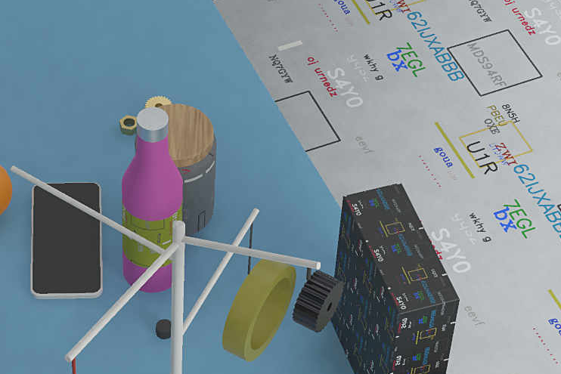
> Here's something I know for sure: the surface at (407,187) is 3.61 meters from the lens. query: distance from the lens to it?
3.61 meters.
